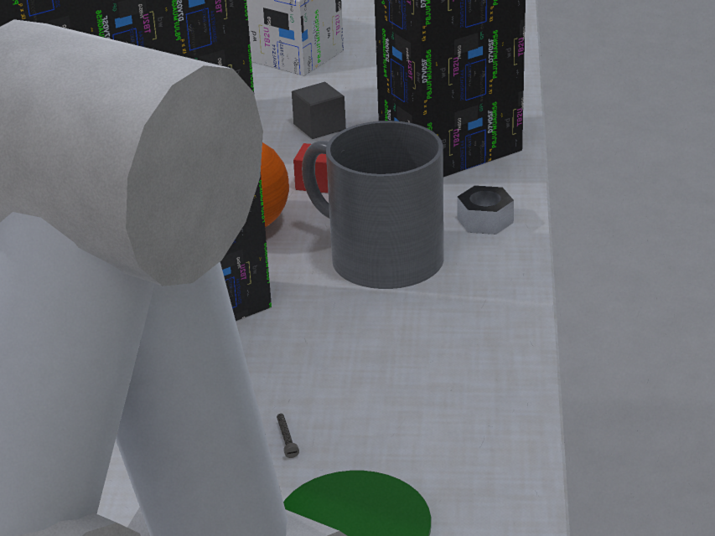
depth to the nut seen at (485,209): 119.2 centimeters
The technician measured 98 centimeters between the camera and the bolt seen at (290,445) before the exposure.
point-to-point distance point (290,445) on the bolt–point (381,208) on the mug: 20.9 centimeters
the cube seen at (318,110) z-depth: 133.6 centimeters
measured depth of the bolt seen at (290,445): 98 centimeters
